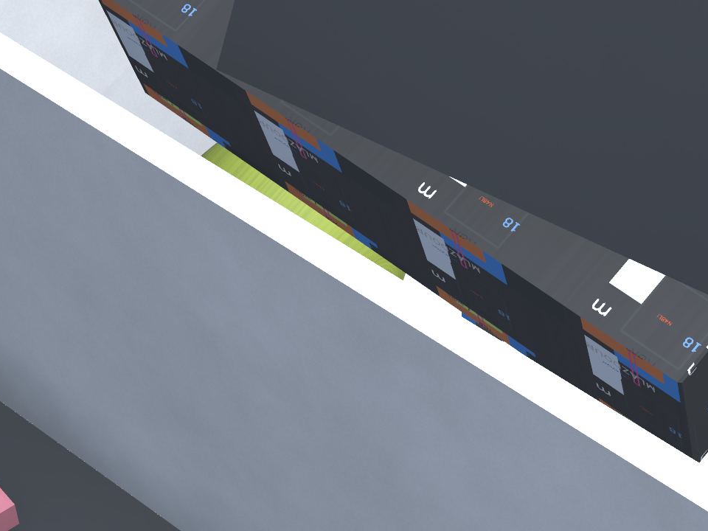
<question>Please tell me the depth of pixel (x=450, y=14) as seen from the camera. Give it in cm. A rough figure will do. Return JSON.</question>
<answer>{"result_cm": 60}</answer>
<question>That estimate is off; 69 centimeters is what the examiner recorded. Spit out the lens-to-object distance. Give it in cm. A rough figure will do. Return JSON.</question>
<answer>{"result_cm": 69}</answer>
